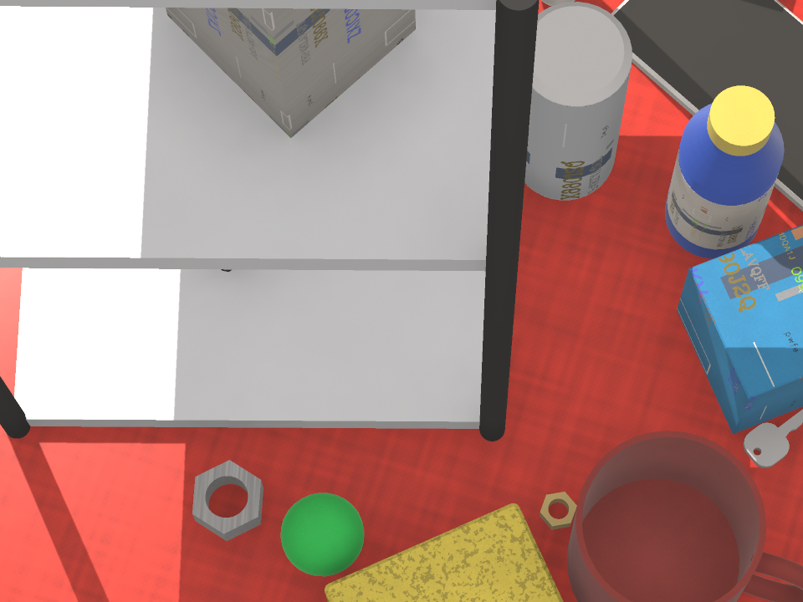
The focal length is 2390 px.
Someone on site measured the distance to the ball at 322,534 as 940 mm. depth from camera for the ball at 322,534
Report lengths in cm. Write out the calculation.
Distance from the camera ~ 94.0 cm (as stated)
Answer: 94.0 cm
